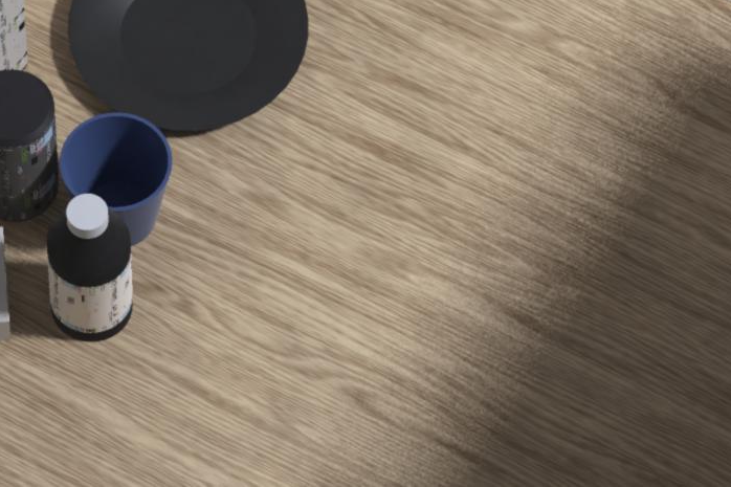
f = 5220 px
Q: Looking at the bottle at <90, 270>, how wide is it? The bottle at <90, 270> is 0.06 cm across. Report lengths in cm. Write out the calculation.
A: 0.06 cm can't be right, so I'll go by the picture.
Distance from the camera ≈ 380.2 cm
Endpoints: (49, 269), (131, 266)
Size in the image = √((131 - 49)² + (269 - 266)²) = 82 px
Physical size = distance from the camera × size in the image / focal length = 380.2 × 82 / 5220 = 6.0 cm
